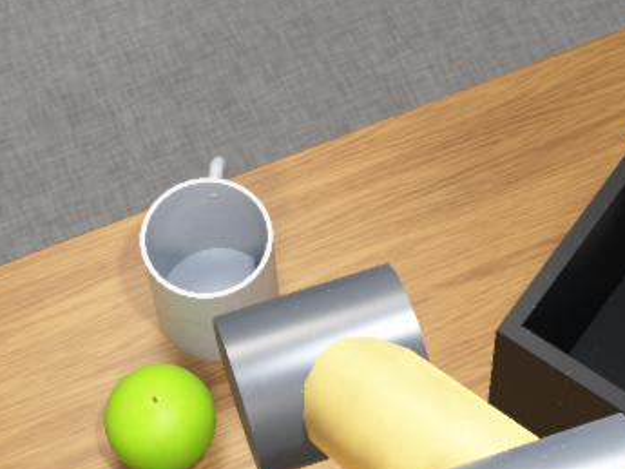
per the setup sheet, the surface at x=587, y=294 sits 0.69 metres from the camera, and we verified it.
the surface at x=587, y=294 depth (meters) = 0.69
